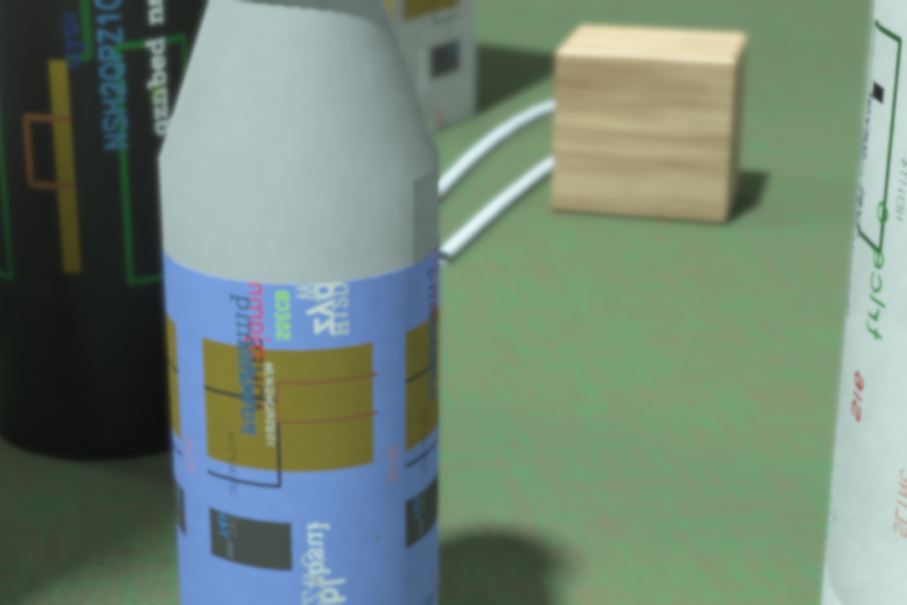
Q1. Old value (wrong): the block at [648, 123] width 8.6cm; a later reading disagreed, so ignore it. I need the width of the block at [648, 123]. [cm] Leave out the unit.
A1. 6.2

